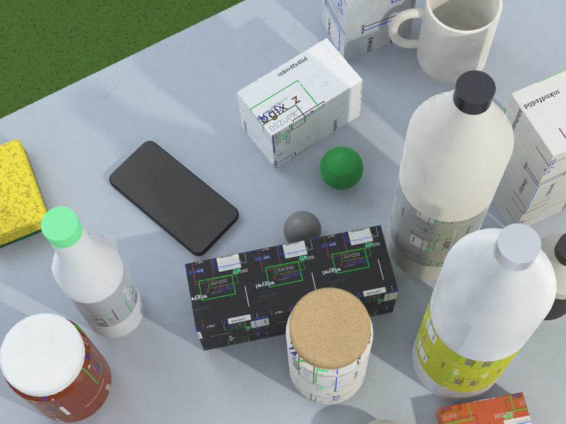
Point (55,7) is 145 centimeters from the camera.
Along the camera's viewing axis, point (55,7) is 145 centimeters out.
